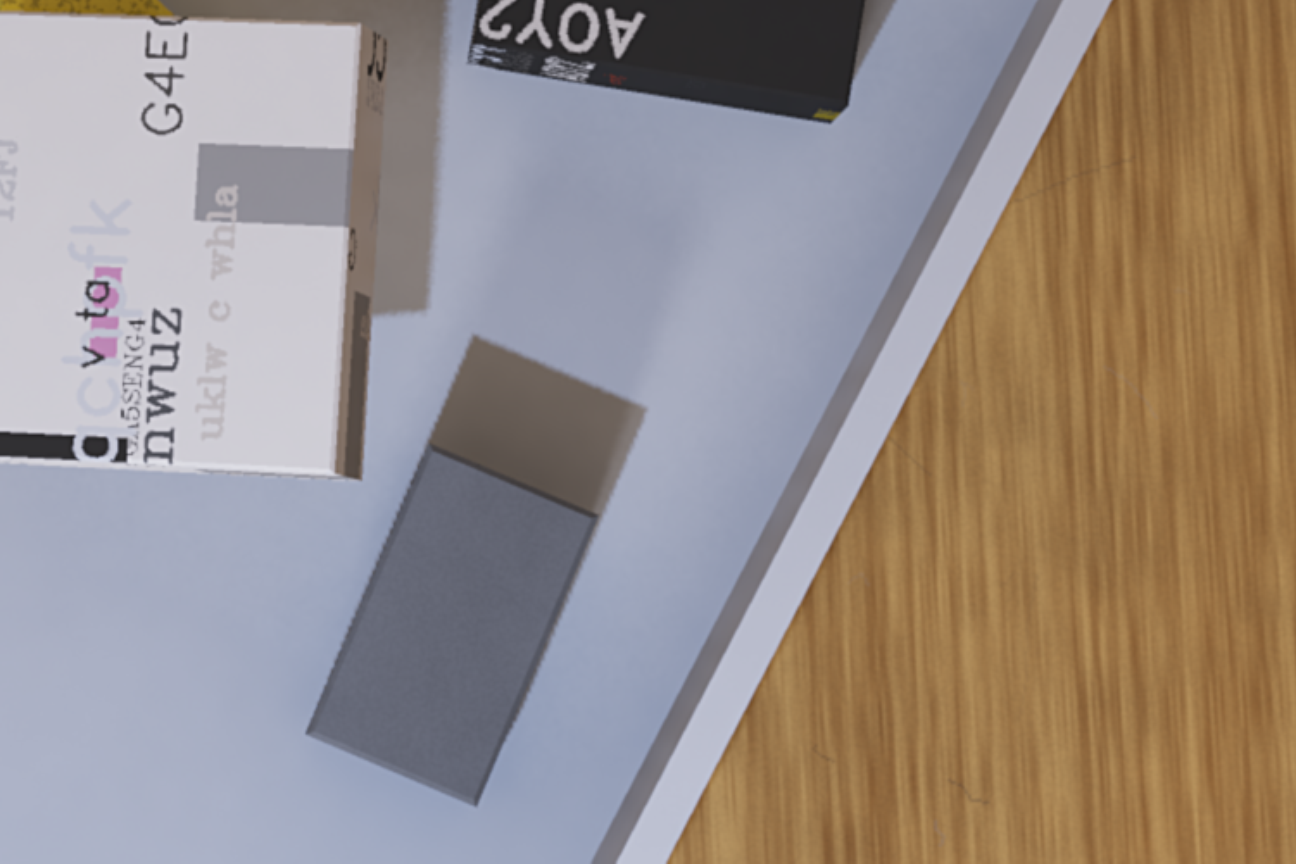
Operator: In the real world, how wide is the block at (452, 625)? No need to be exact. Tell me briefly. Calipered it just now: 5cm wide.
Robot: The true width of the block at (452, 625) is 5cm.
